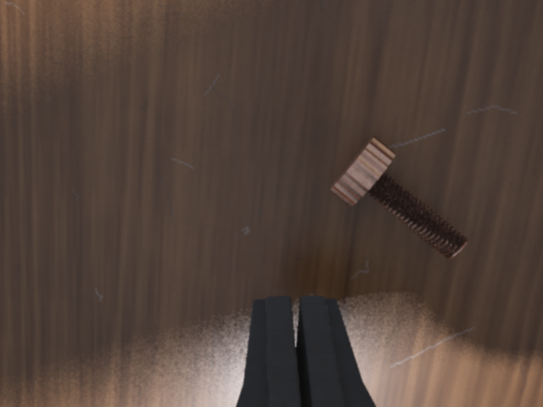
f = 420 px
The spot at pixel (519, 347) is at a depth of 124 millimetres.
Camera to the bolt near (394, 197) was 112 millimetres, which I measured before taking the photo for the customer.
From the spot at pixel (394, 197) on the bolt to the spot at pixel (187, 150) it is 66 millimetres.
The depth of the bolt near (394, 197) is 112 millimetres.
